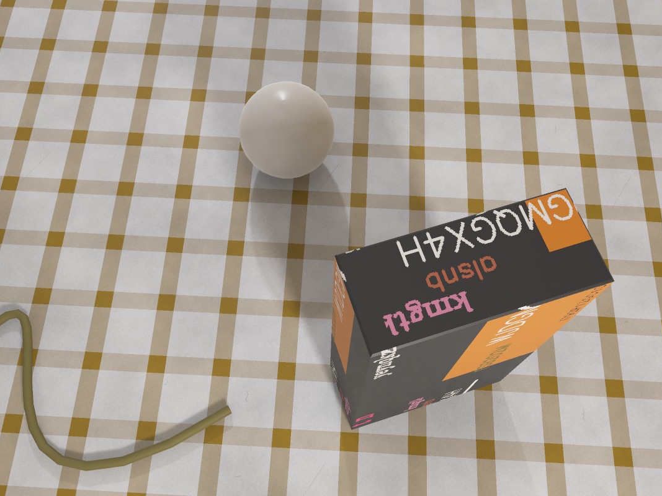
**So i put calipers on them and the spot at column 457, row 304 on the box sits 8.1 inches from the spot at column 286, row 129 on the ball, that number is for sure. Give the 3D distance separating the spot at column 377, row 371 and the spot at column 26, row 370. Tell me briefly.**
Straight line: 9.8 inches.

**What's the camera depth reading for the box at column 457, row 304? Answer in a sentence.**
The camera is 9.6 inches from the box at column 457, row 304.

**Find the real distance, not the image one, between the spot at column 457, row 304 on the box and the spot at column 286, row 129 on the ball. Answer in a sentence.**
It's 8.1 inches.

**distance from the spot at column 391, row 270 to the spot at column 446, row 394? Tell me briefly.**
6.4 inches

